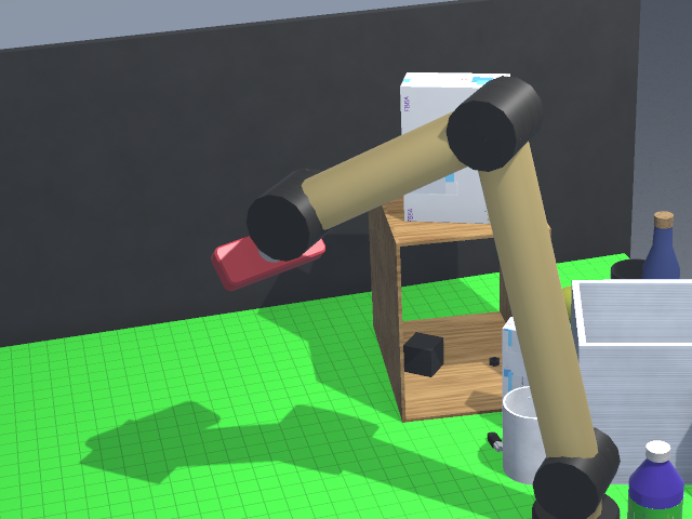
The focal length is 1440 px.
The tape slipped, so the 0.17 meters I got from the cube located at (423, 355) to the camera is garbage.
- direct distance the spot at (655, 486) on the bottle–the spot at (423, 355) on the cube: 0.58 meters
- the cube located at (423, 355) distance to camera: 2.28 meters
